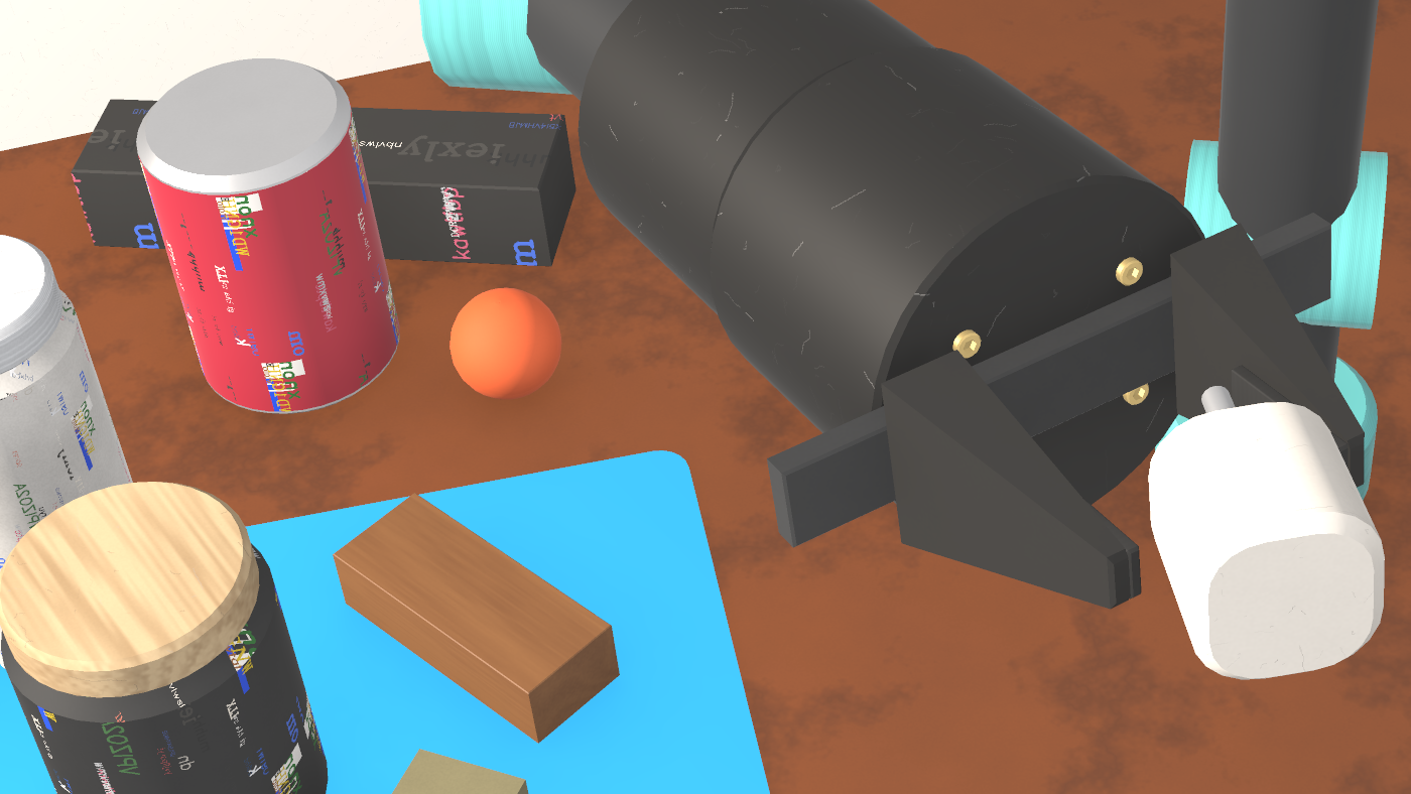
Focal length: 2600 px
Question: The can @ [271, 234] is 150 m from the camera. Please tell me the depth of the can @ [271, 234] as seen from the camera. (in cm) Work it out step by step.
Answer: 150 m can't be right, so I'll go by the picture.
Physical size ~ 12.7 cm
Opposite edges: (227, 62), (314, 409)
Apparent size = sqrt((314 - 227)**2 + (409 - 62)**2) = 358 px
Depth = focal length * physical size / apparent size = 2600 * 12.7 / 358 = 92.2 cm
